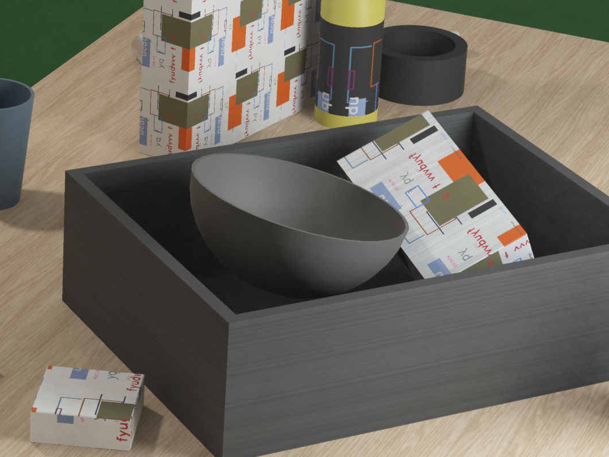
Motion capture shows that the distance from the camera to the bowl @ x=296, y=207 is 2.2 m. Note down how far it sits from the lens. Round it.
2.2 m
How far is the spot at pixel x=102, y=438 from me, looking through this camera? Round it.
2 m
